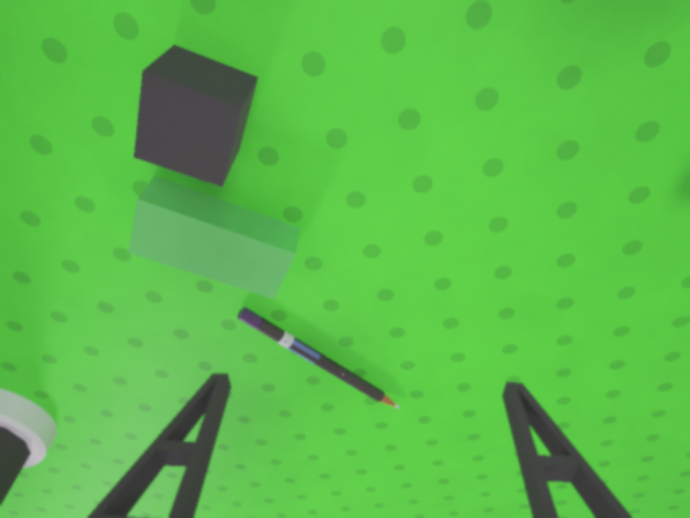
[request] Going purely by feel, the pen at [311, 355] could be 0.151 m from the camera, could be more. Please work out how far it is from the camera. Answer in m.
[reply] about 0.292 m
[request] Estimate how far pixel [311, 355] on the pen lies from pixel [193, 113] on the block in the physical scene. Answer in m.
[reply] about 0.173 m
